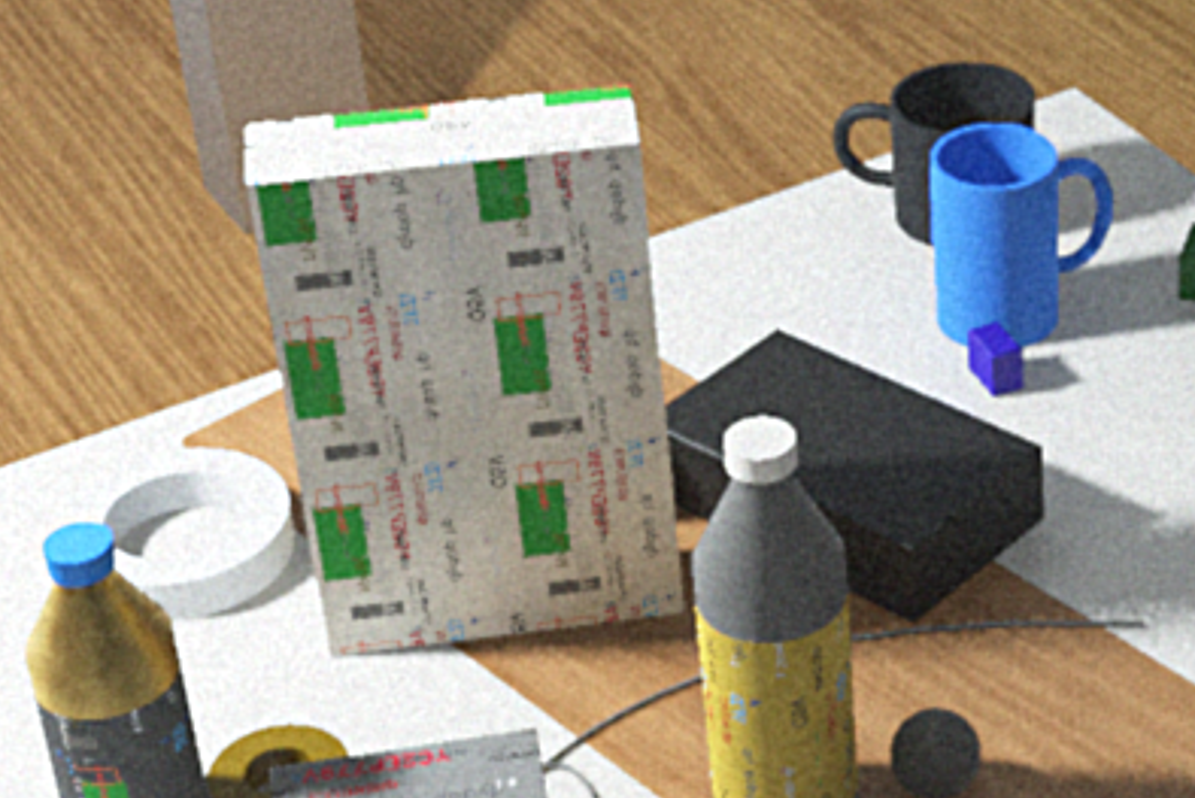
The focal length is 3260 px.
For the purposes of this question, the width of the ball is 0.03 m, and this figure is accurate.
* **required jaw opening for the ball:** 0.03 m.
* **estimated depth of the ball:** 1.11 m.
